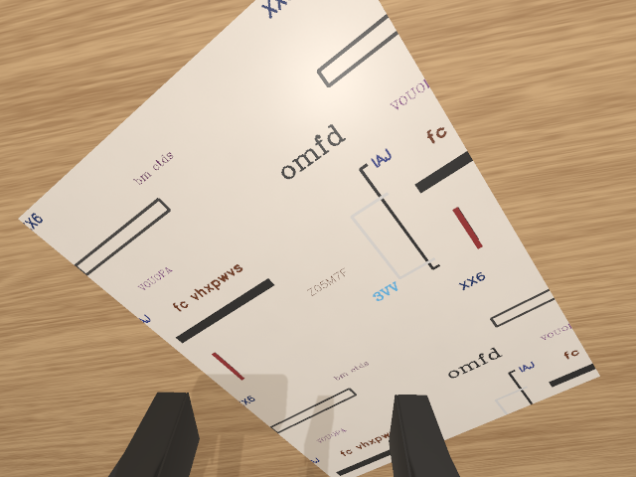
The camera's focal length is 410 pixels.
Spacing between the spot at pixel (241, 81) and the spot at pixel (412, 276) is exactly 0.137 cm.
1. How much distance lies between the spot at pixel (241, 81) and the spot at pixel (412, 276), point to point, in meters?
I think there's been a mix-up: it looks like 0.137 m, not 0.137 cm.
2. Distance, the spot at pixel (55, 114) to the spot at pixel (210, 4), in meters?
That's roughly 0.091 m.
